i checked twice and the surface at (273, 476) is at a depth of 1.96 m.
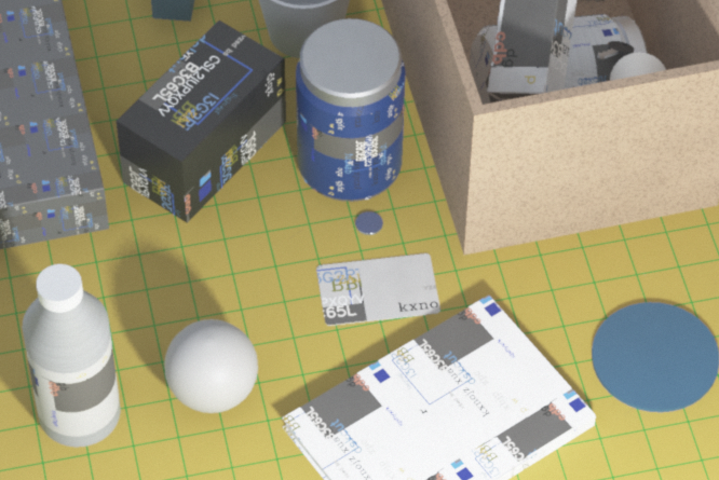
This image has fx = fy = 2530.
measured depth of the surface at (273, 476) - 1.96 m
